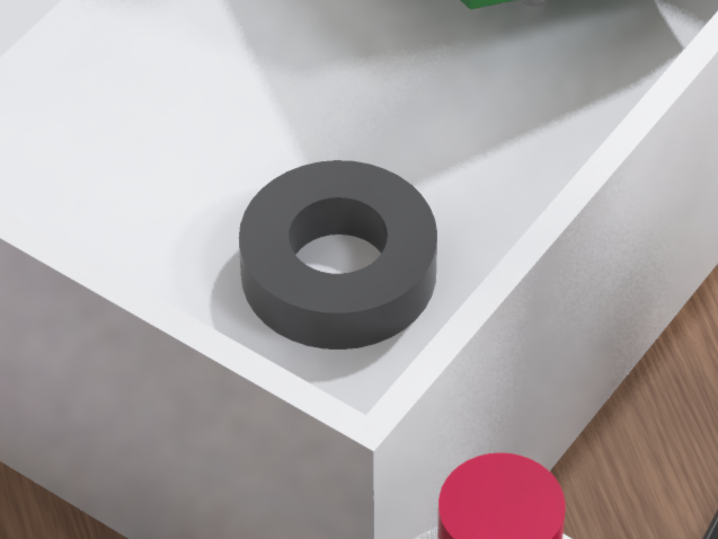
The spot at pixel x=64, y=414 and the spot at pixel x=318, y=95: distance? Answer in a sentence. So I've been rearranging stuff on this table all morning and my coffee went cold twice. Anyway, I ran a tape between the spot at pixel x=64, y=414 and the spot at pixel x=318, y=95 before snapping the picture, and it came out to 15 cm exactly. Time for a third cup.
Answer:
The segment joining the spot at pixel x=64, y=414 and the spot at pixel x=318, y=95 has a length of 15 cm.
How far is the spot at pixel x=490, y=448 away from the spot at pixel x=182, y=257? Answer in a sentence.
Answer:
The straight-line distance between the spot at pixel x=490, y=448 and the spot at pixel x=182, y=257 is 12 cm.
